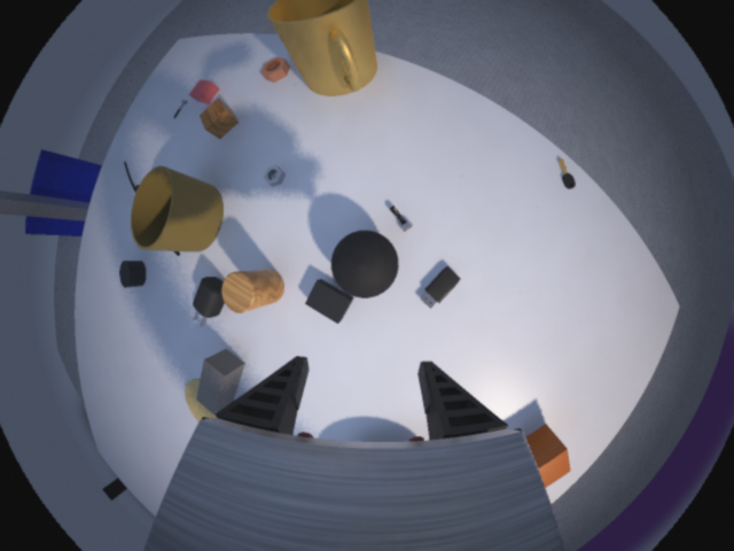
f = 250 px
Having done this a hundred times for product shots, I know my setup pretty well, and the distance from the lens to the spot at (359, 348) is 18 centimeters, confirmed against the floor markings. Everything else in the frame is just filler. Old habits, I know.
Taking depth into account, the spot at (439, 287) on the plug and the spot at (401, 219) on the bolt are 5 centimeters apart.
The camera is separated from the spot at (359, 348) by 18 centimeters.
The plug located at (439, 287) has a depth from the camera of 16 centimeters.
